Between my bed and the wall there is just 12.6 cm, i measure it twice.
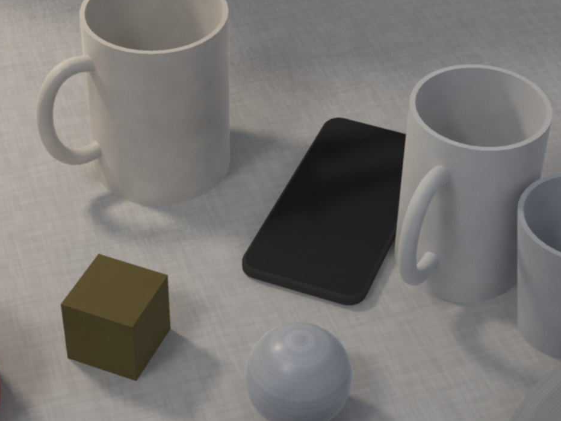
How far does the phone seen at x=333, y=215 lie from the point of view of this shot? 81.5 cm.
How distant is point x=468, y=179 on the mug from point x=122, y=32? 25.1 cm.
